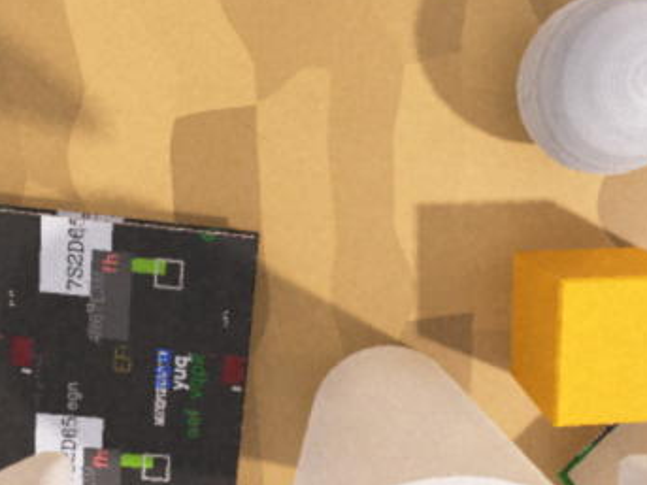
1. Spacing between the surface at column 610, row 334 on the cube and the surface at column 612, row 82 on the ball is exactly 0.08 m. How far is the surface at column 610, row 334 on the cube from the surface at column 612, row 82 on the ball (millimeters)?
80 mm
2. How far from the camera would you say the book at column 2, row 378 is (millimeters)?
246 mm
